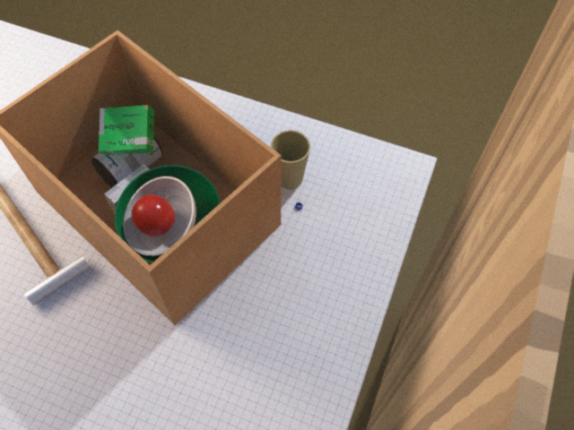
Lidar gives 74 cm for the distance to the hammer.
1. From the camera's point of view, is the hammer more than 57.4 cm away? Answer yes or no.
yes
